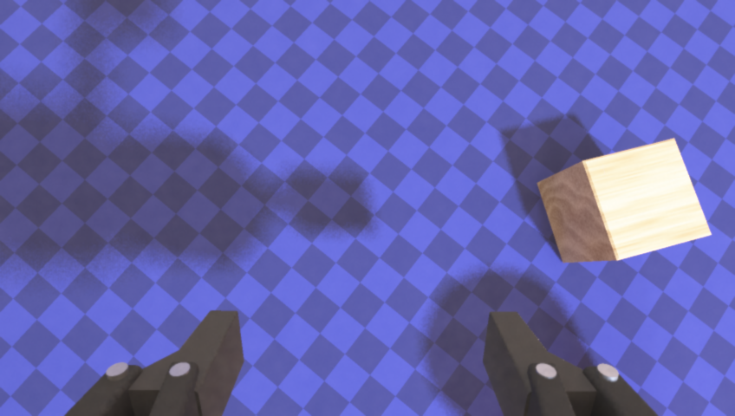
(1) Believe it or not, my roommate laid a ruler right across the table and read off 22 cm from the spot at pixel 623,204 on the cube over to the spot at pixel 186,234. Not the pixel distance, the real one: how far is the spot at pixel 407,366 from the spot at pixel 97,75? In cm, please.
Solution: Around 24 cm.
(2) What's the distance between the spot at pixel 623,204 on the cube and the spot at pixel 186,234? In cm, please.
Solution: 22 cm.
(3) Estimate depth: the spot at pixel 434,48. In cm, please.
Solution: Around 24.3 cm.
